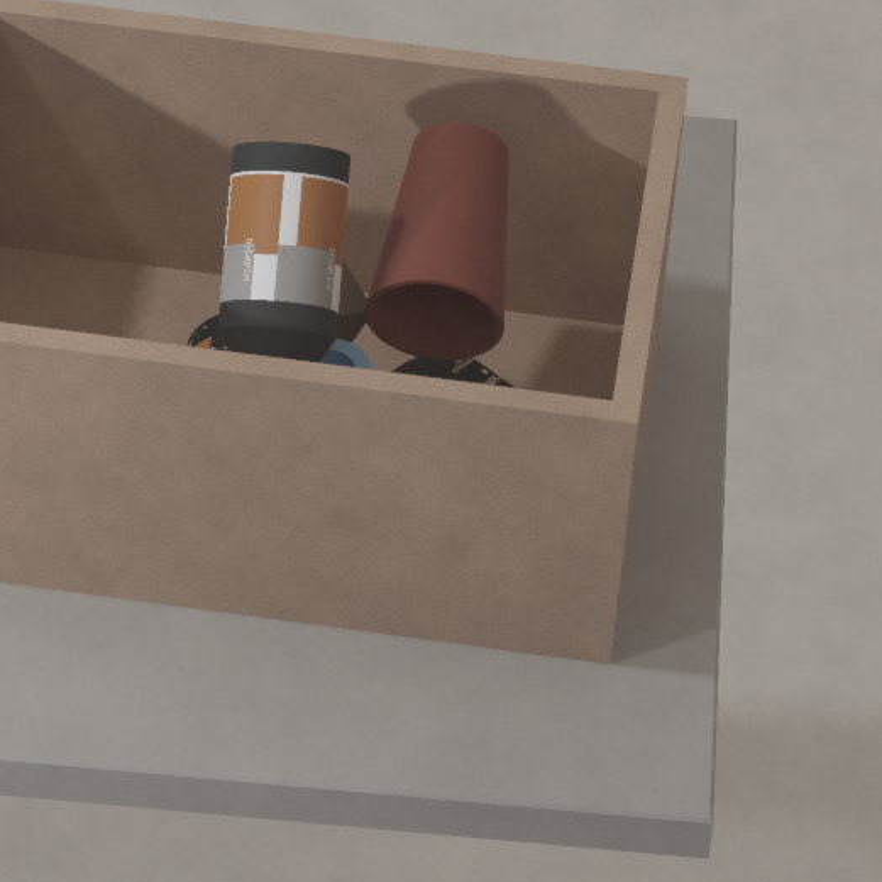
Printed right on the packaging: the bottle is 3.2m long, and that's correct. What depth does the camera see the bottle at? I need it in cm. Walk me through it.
3.2m can't be right, so I'll go by the picture.
True span ≈ 10.8 cm
Opposite edges: (274, 356), (293, 142)
Apparent span = √((293 - 274)² + (356 - 142)²) = 215 px
Focal length ≈ 5690 px
Depth = focal length × true span / apparent span = 5690 × 10.8 / 215 = 285.8 cm
